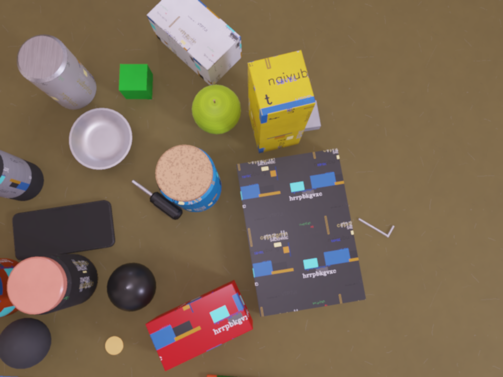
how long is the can about 12.6 centimetres
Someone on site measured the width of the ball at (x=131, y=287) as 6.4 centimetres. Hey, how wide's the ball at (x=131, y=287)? 6.4 centimetres
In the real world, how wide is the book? about 14.7 centimetres
